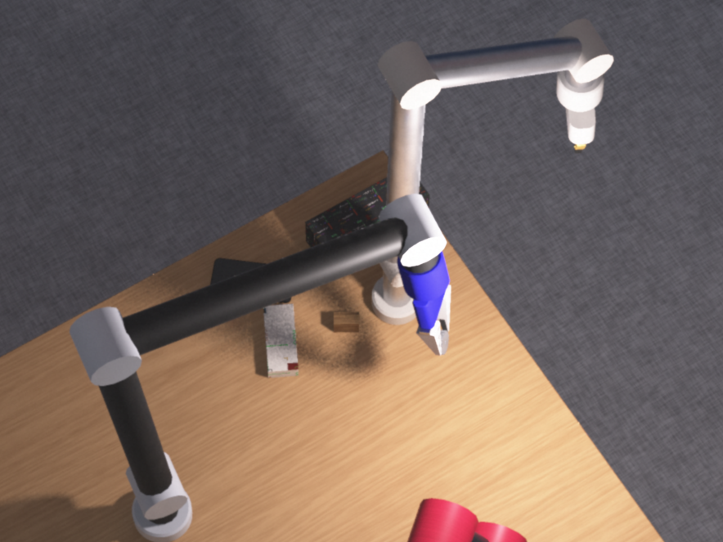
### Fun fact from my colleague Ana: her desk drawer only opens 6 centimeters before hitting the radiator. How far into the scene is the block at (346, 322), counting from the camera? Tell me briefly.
Somewhere near 370 centimeters.

